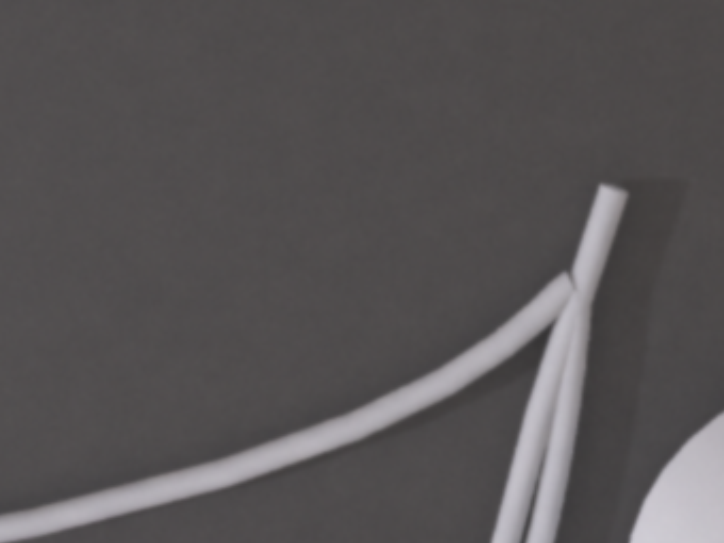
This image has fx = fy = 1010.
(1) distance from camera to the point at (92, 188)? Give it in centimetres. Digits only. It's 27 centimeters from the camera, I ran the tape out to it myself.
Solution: 27
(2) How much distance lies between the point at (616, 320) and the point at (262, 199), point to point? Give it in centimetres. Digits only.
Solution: 9.9
